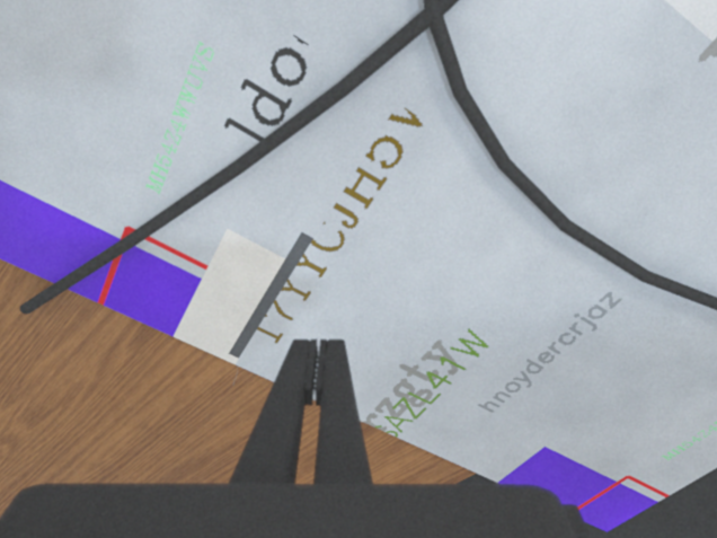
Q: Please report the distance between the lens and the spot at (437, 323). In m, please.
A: about 0.213 meters
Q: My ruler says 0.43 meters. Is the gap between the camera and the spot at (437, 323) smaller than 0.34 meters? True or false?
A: false
